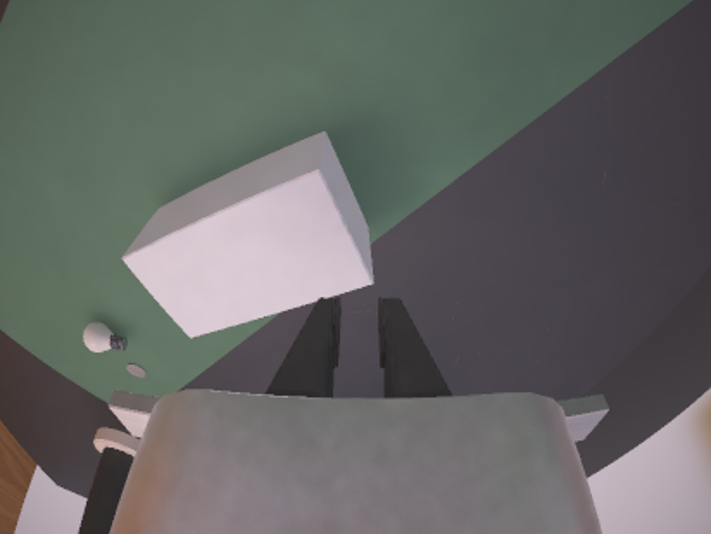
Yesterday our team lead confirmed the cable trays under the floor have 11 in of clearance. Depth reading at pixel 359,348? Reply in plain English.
The distance from the camera to pixel 359,348 is 10.6 in.
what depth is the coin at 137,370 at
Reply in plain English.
The z-distance from the camera to the coin at 137,370 is 11.2 in.
